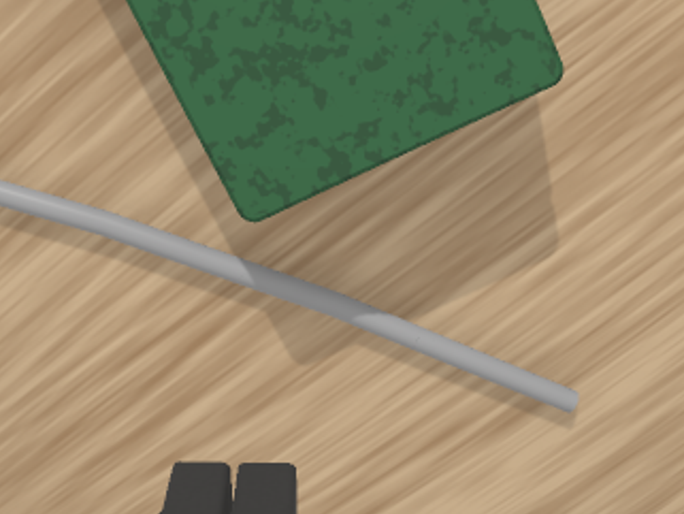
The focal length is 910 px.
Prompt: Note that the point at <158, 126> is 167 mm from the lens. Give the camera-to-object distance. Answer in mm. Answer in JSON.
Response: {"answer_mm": 167}

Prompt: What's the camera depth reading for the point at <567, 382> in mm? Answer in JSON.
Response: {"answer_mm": 188}

